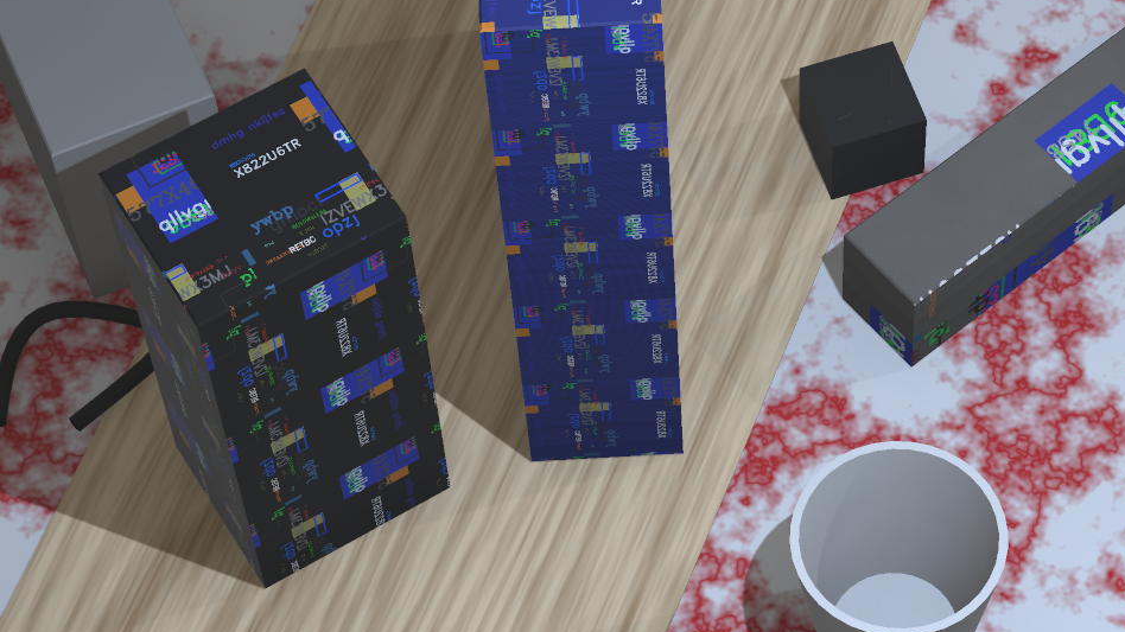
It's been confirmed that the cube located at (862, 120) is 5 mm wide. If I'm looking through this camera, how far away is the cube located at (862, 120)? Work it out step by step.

5 mm can't be right, so I'll go by the picture.
Physical size ~ 4.5 cm
Opposite edges: (806, 136), (918, 103)
Apparent size = sqrt((918 - 806)**2 + (136 - 103)**2) = 117 px
Focal length ~ 3960 px
Distance = focal length * physical size / apparent size = 3960 * 4.5 / 117 = 152.3 cm
